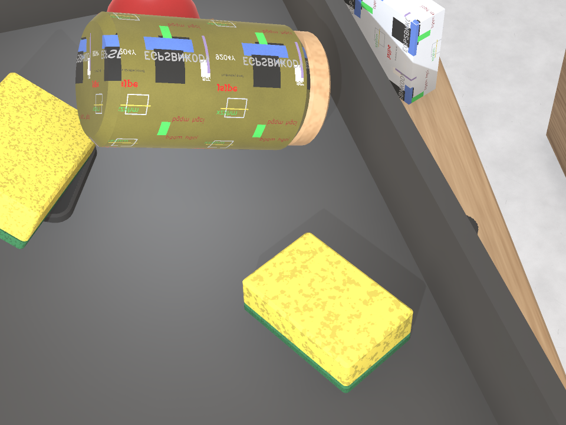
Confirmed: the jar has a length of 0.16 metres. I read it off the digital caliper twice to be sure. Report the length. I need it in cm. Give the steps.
Actual span = 16.0 cm (given)
Answer: 16.0 cm
